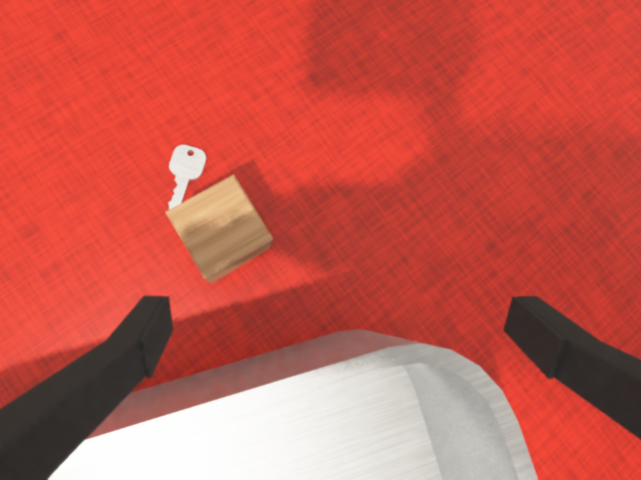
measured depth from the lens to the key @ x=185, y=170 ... 207 mm
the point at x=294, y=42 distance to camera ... 237 mm
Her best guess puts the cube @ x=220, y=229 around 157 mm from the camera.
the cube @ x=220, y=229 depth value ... 171 mm
